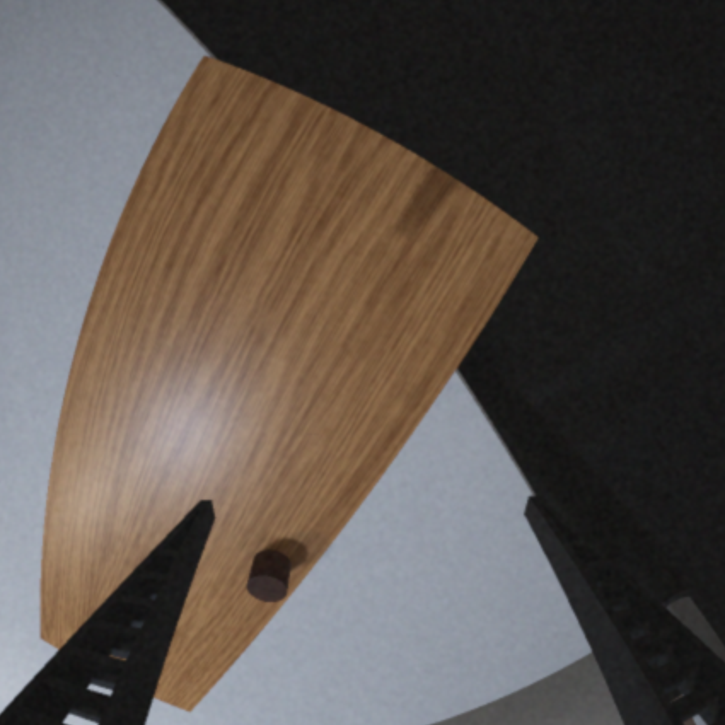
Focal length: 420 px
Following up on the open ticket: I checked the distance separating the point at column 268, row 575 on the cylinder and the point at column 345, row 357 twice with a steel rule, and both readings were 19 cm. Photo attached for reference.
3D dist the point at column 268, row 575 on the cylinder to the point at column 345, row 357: 19 cm
